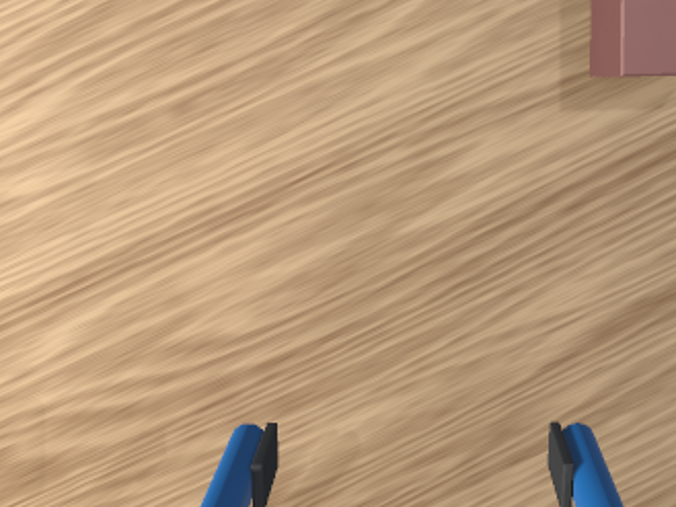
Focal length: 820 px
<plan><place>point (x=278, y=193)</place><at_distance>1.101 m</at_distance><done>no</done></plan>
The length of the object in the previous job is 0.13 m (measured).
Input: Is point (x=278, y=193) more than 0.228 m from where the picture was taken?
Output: yes
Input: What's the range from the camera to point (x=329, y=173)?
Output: 0.318 m
